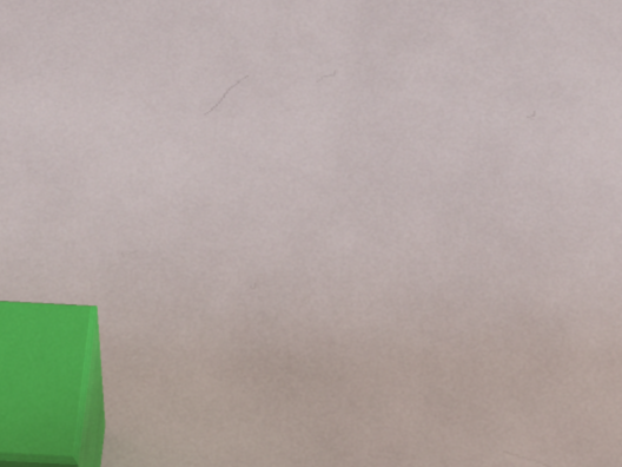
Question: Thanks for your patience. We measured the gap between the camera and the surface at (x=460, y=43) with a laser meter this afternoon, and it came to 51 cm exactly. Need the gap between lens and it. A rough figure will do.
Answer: Using the given value, 51 cm.

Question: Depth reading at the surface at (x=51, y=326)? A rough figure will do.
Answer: 43 cm from the camera.

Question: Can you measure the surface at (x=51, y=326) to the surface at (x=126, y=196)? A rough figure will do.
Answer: 6 cm

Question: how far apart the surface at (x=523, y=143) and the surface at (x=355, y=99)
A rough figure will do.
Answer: Straight line: 3 cm.

